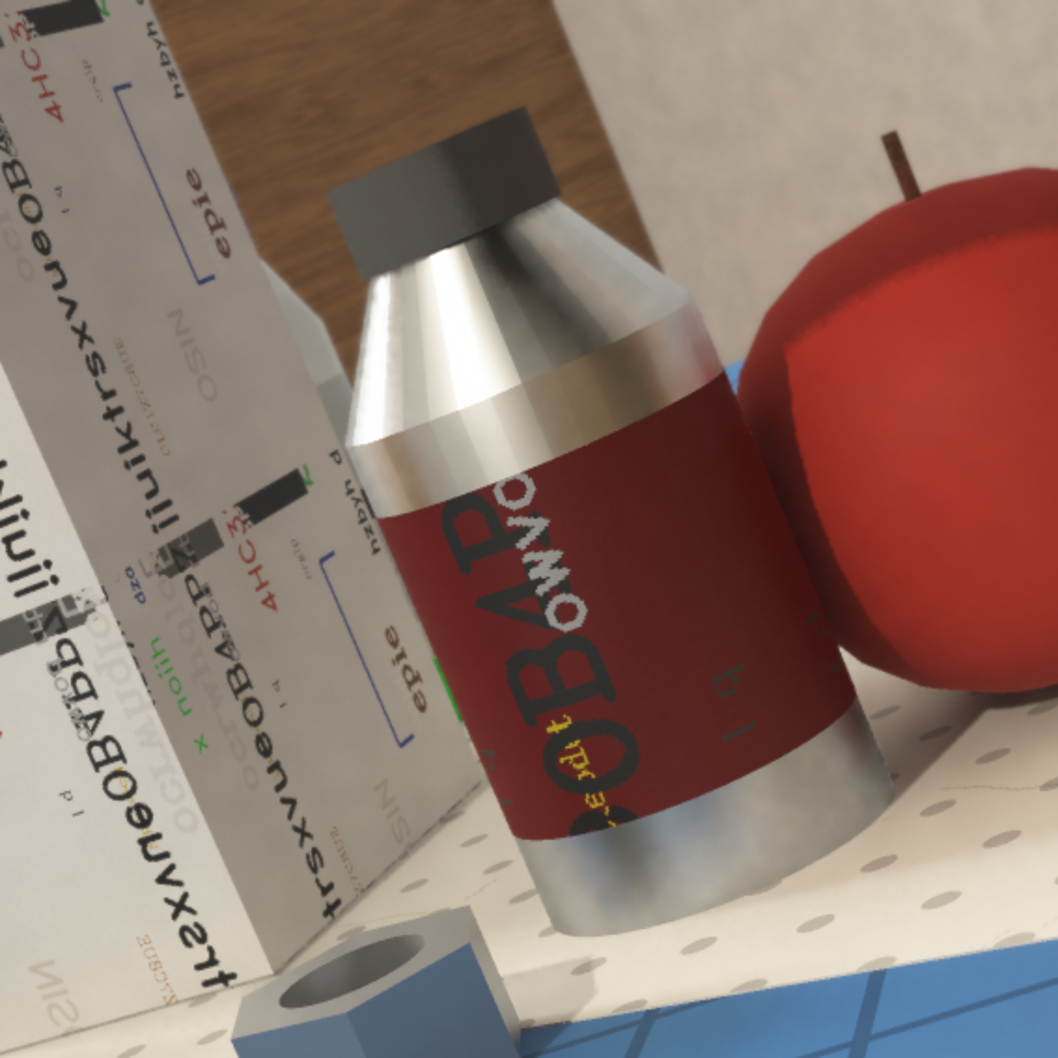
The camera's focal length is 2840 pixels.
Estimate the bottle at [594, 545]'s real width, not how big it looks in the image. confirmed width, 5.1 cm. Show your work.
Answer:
True span ≈ 5.1 cm (given)
There's nothing to calculate: the width is 5.1 cm.
